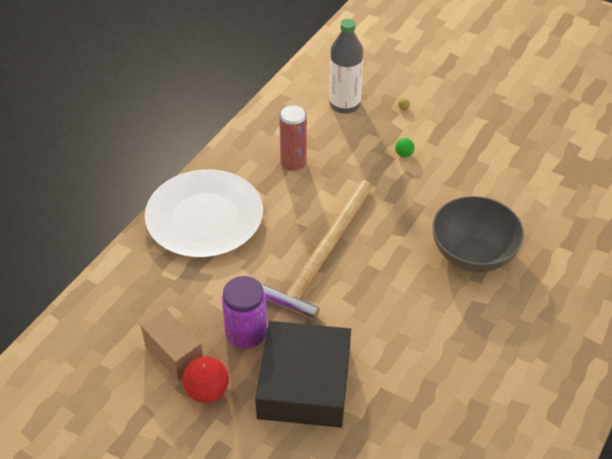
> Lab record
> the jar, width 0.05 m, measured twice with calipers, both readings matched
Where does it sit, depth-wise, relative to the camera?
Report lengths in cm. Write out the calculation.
True span ≈ 5.0 cm (from the question)
Edge pixels: (223, 313), (266, 311)
Span in the image = √((266 - 223)² + (313 - 311)²) = 43 px
Focal length ≈ 970 px
Distance from the camera = focal length × true span / span in the image = 970 × 5.0 / 43 = 112.8 cm
